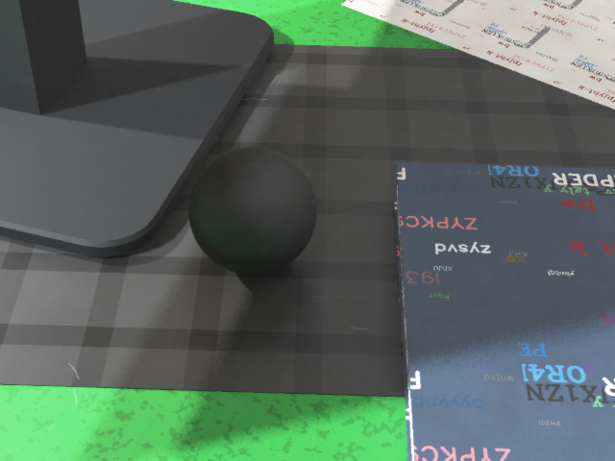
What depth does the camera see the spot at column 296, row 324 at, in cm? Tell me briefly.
44 centimetres from the camera.
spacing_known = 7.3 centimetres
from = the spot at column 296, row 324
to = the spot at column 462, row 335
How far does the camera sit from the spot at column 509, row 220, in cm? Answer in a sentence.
The depth is 46.1 centimetres.
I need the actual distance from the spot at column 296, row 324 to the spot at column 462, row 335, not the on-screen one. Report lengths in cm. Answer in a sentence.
It comes to 7.3 centimetres.
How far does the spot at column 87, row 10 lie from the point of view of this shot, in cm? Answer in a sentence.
It's 61.2 centimetres away.
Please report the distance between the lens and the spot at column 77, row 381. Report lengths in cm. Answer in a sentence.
The depth is 41.1 centimetres.
